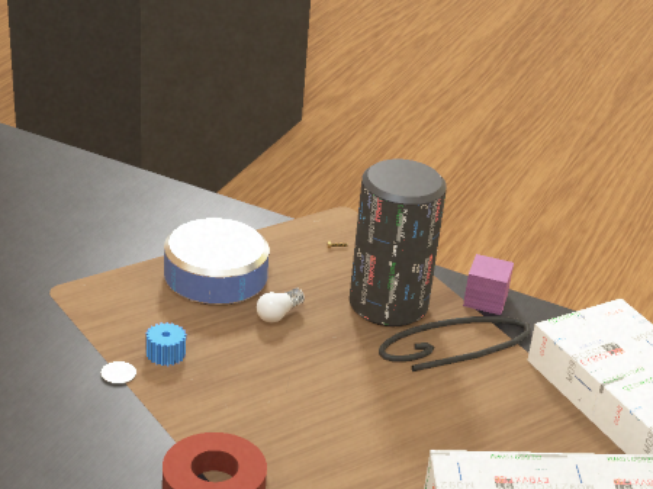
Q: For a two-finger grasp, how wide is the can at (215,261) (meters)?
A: 0.082 m
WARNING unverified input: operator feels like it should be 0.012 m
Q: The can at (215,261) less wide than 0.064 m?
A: no
